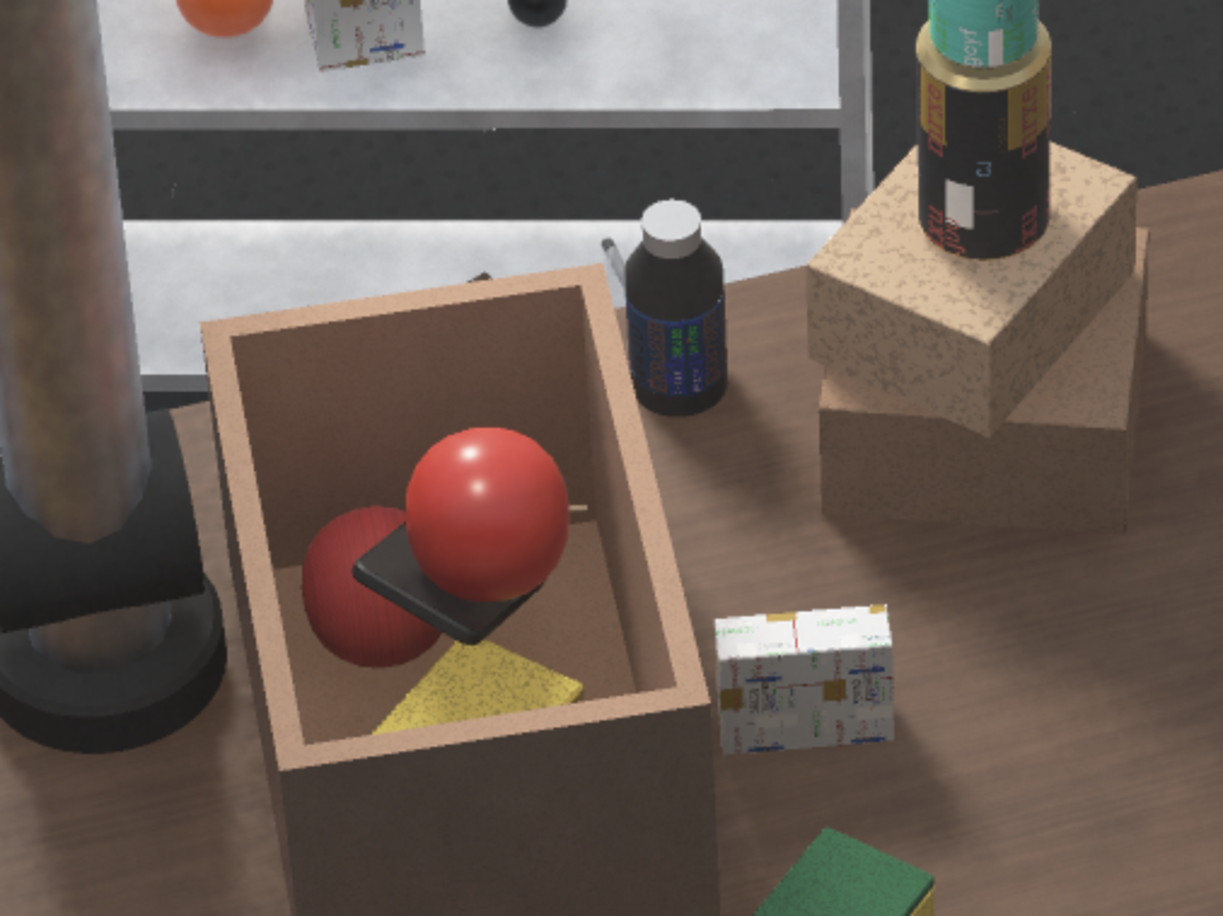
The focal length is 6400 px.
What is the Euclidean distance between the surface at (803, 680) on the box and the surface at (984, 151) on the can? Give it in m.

about 0.27 meters

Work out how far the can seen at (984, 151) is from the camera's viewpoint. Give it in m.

about 3.14 meters

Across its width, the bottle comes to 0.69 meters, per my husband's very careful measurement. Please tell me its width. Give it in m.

That 0.69 meters doesn't fit this picture. I'd estimate 0.05 meters.

